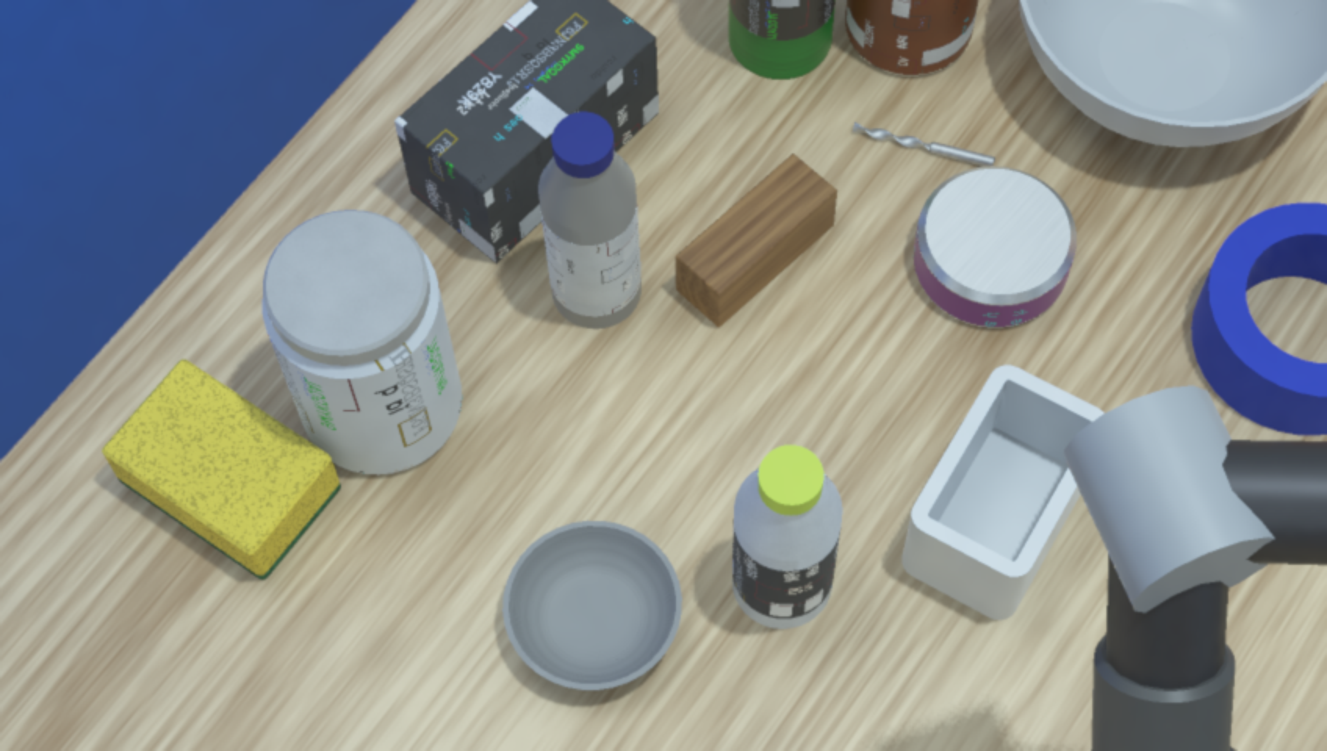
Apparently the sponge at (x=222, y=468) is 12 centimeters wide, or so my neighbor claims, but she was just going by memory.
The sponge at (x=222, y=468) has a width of 7.1 centimeters.
